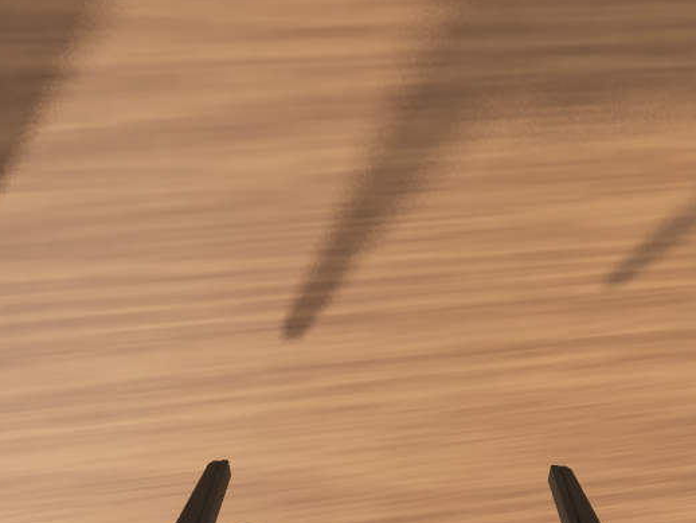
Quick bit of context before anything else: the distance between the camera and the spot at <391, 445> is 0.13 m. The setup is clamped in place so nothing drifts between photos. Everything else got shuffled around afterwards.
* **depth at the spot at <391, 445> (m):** 0.13
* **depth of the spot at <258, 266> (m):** 0.1
